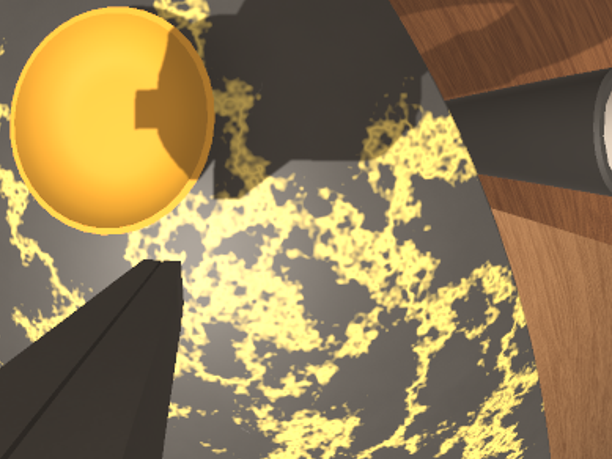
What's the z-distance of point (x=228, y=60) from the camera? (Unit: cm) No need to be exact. 16 centimetres
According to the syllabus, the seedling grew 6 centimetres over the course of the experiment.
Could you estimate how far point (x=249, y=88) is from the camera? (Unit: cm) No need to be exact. 17 centimetres
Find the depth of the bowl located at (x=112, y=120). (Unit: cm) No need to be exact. 16 centimetres
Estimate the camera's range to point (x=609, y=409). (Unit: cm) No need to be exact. 138 centimetres
